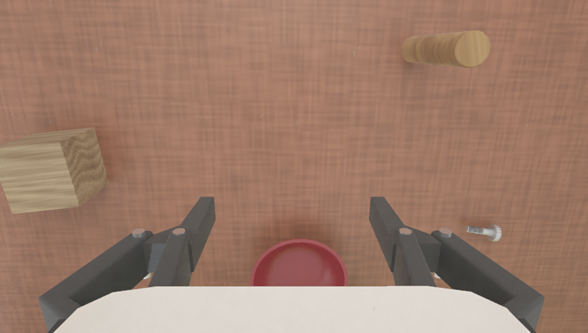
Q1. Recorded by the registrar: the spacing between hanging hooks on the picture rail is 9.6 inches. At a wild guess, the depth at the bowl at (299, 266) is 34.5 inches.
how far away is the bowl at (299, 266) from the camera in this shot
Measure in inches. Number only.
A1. 12.7

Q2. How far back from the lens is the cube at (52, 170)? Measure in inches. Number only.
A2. 9.6

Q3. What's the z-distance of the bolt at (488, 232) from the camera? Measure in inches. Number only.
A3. 12.4

